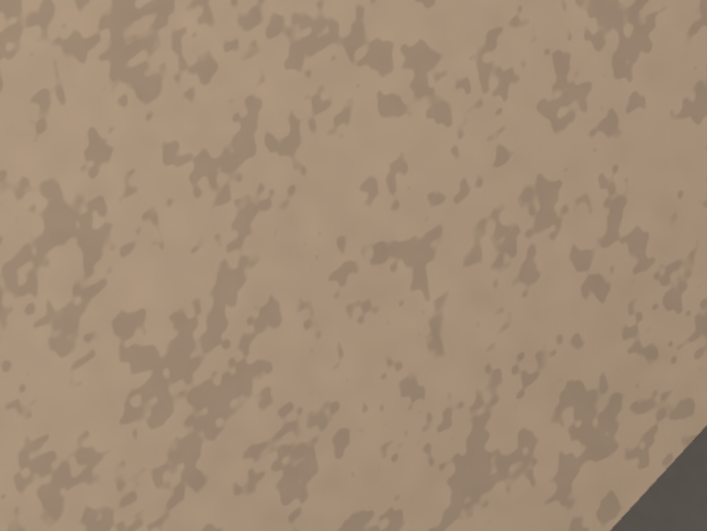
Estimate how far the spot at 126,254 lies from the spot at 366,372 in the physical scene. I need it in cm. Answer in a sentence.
My estimate is 3cm.
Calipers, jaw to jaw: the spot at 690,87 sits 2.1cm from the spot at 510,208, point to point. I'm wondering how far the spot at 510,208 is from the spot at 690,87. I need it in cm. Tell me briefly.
Straight line: 2.1cm.
